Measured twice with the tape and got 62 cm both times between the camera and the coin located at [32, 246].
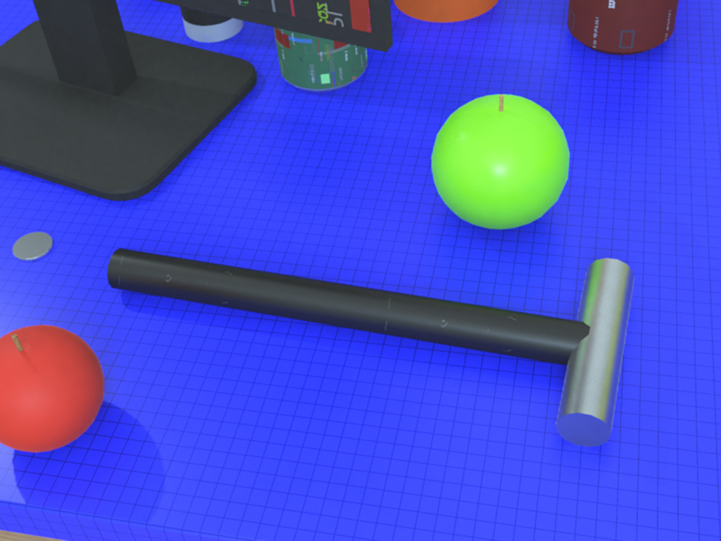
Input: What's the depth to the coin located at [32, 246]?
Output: 62 cm.
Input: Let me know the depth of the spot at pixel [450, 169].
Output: Roughly 56.4 cm.
